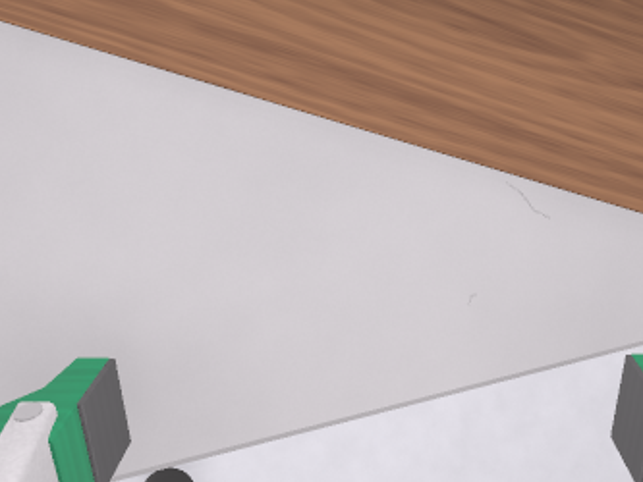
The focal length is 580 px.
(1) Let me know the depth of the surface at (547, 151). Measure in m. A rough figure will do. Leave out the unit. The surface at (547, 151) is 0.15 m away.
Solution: 0.15
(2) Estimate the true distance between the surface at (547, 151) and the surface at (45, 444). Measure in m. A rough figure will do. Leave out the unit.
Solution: 0.13
